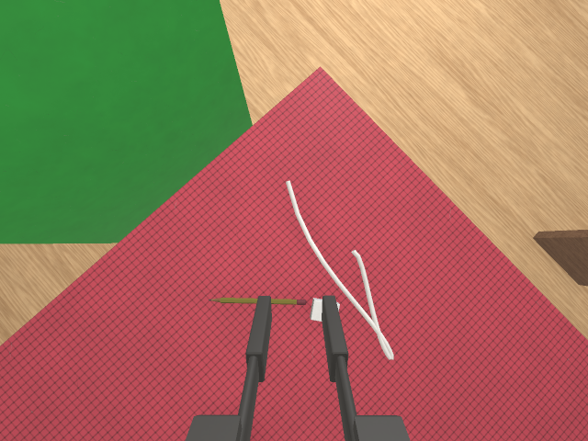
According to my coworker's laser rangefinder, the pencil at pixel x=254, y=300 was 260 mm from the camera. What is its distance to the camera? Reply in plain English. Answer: The camera is 260 mm from the pencil at pixel x=254, y=300.
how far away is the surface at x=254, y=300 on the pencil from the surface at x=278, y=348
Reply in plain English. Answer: I get 57 mm.
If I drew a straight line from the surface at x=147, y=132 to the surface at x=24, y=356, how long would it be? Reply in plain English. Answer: I get 387 mm.
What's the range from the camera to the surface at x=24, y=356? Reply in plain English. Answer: Depth: 251 mm.
